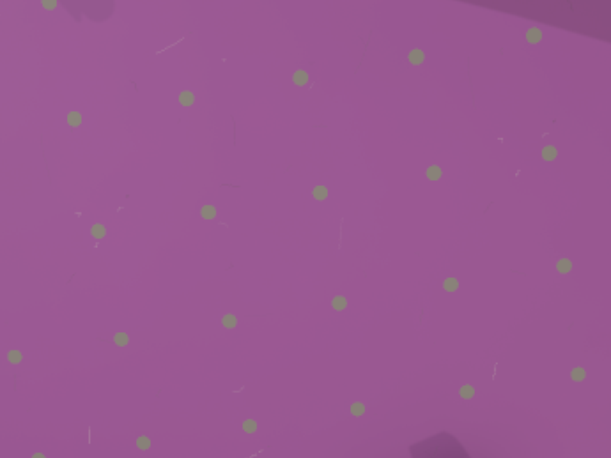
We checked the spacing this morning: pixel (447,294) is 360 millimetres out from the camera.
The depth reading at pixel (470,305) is 360 millimetres.
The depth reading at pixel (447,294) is 360 millimetres.
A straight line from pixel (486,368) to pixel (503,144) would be 94 millimetres long.
